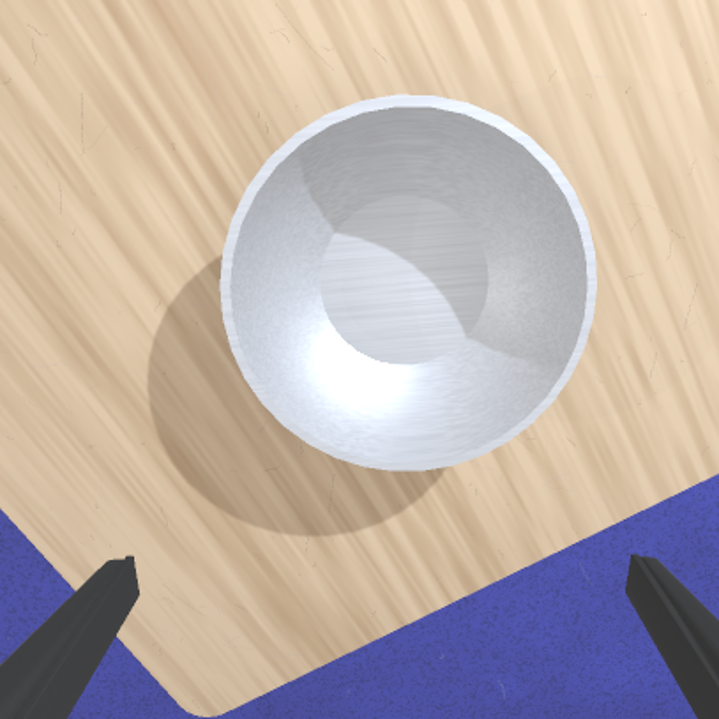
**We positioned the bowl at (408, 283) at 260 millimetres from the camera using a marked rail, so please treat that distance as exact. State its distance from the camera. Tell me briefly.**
Along the camera's viewing axis, the bowl at (408, 283) is 260 millimetres out.

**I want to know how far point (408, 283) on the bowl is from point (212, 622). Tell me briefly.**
The direct distance between point (408, 283) on the bowl and point (212, 622) works out to 207 millimetres.

